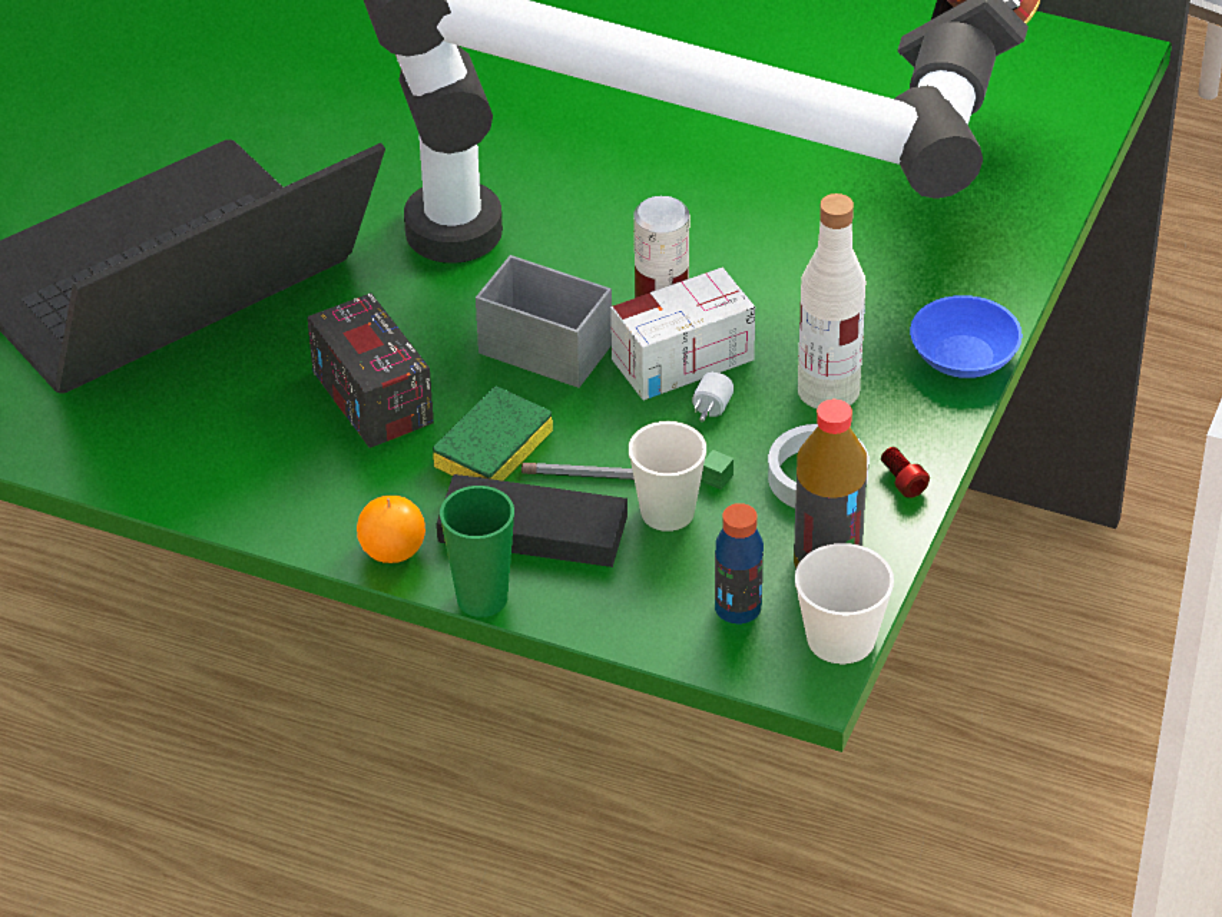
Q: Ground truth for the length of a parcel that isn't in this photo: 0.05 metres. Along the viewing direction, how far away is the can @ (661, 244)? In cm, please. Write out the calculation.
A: True span ~ 8.9 cm
Edges: (661, 197), (661, 288)
Apparent span = 288 - 197 = 91 px
Focal length ~ 3290 px
Distance = focal length * true span / apparent span = 3290 * 8.9 / 91 = 321.8 cm
